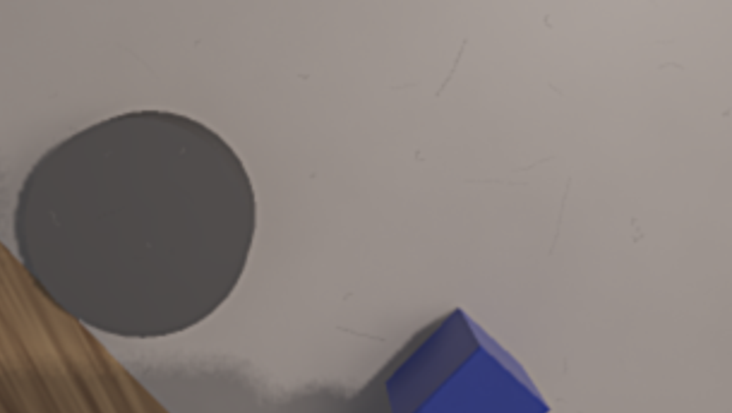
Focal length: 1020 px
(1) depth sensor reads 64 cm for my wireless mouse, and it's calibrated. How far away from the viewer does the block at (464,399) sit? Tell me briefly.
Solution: 27.2 cm or so.
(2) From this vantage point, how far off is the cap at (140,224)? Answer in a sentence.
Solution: I'd say 27.2 cm.
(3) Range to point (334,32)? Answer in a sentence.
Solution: It's roughly 29.5 cm from the lens.
